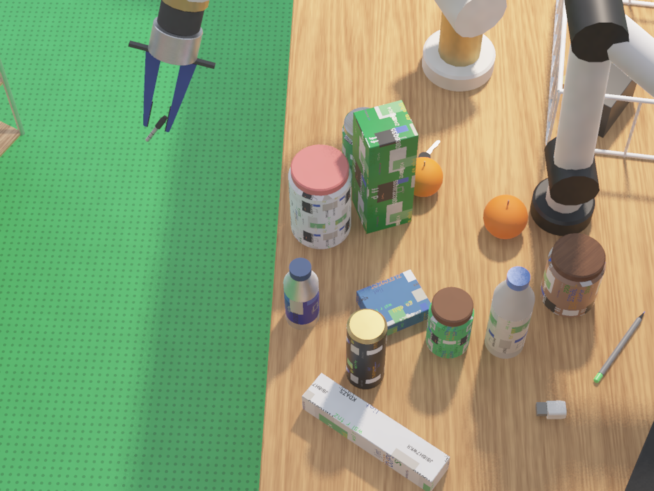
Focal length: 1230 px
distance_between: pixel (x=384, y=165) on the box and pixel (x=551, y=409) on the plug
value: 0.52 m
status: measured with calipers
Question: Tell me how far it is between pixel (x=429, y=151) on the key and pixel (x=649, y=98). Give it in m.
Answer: 0.49

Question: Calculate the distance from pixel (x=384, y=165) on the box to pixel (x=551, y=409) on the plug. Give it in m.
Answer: 0.52

